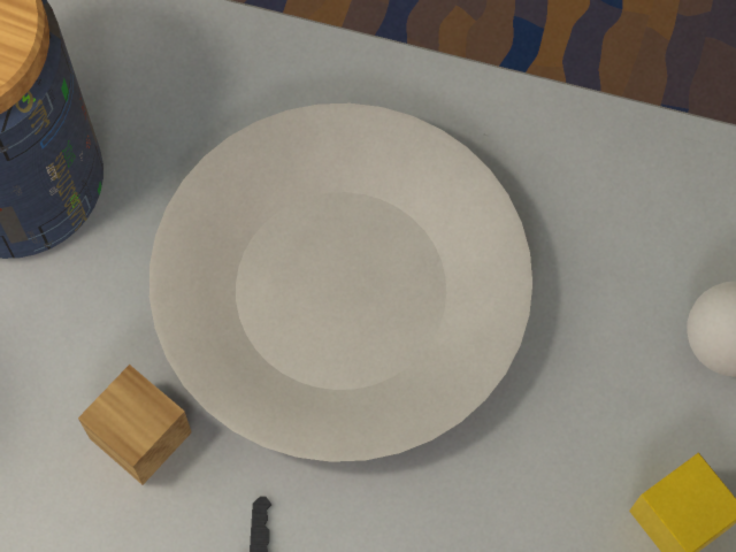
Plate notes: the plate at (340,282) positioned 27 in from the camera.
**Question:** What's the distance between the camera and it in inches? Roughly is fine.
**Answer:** 27

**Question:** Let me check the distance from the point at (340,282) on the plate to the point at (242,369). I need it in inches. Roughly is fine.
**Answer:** 2

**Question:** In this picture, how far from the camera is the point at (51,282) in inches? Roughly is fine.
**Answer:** 27

